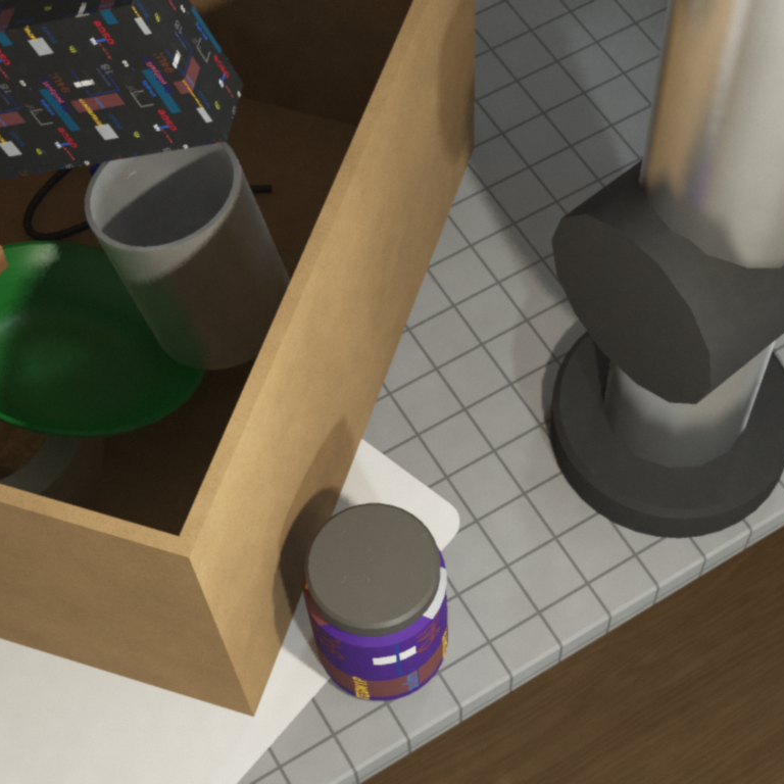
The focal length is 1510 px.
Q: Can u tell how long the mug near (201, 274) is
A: 0.122m
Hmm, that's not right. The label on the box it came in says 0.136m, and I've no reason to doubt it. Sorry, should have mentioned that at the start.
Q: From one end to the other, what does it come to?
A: 0.136m
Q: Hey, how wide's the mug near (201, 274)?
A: 0.089m
